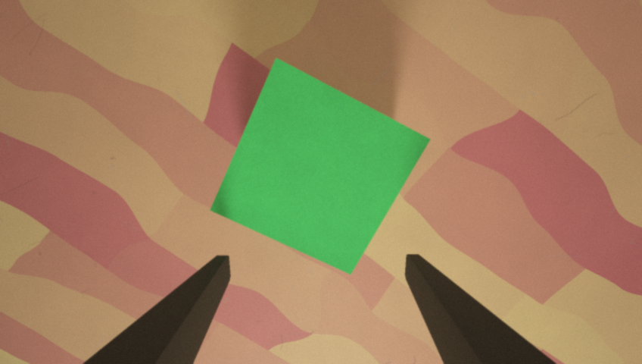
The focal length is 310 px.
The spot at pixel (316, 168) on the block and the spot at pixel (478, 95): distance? about 96 mm
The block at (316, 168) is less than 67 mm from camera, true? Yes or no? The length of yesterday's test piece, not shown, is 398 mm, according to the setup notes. no
